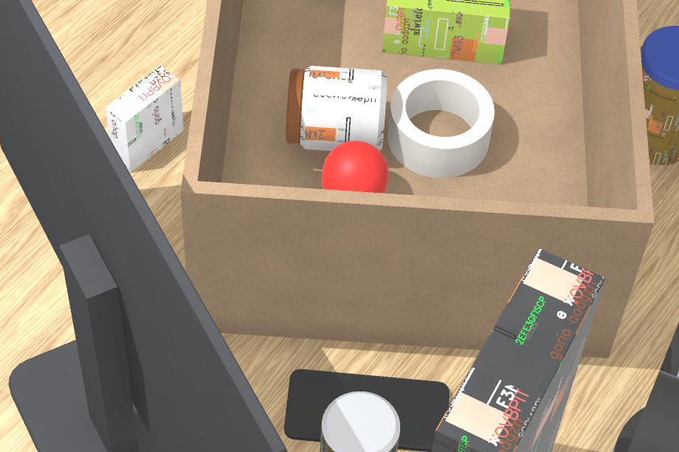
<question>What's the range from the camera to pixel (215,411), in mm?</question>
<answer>1058 mm</answer>
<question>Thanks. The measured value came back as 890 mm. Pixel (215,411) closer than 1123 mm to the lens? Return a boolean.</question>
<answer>true</answer>
